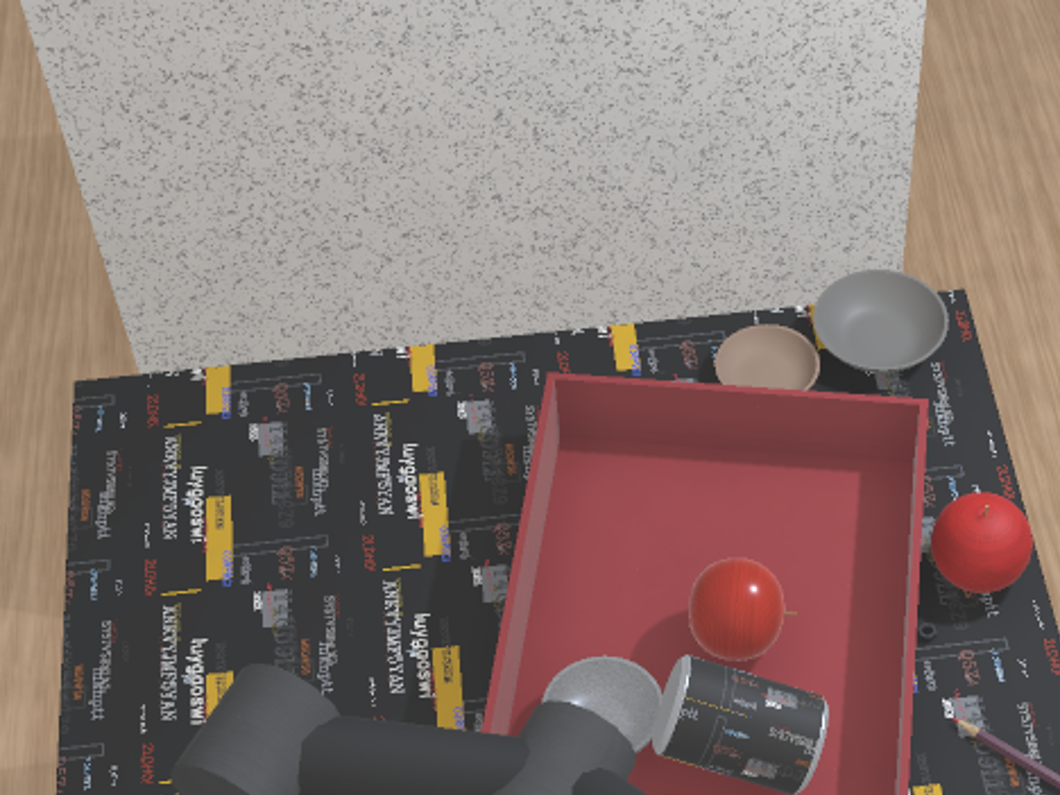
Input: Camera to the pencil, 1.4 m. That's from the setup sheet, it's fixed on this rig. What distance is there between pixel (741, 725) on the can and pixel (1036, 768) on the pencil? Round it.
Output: Straight line: 0.2 m.
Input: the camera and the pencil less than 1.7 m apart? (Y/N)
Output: Y.
